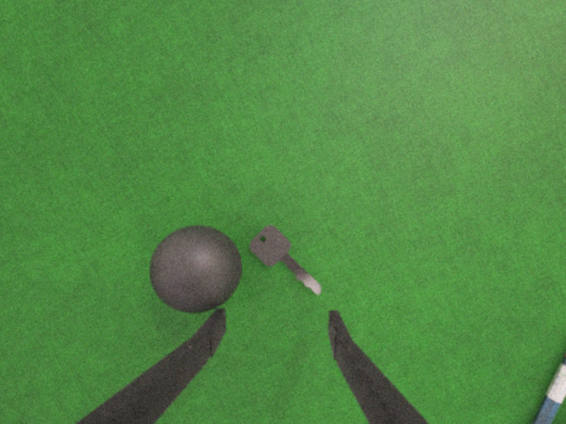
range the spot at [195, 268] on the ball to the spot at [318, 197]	8.4 cm
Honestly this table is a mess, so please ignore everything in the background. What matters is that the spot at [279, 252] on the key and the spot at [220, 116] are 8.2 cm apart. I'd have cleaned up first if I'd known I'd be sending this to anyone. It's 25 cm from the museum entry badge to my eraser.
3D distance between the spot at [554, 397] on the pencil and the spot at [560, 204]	11.2 cm
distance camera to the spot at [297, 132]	15.7 cm
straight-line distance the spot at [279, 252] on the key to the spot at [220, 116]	8.2 cm
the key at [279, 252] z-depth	15.5 cm
